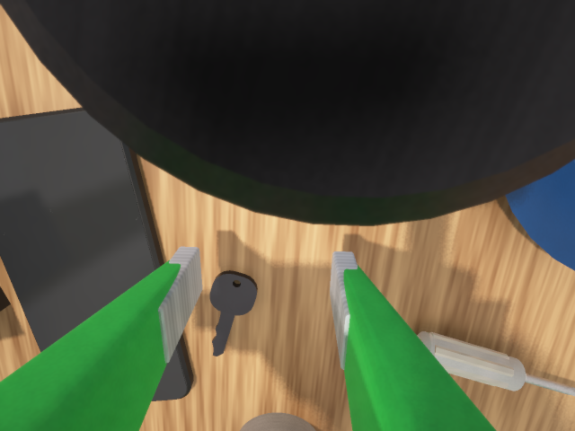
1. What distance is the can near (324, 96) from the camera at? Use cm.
2.6
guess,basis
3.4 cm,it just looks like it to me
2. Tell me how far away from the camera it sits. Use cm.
2.6
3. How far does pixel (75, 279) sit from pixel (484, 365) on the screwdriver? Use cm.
19.8
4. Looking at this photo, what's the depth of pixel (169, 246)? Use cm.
16.4
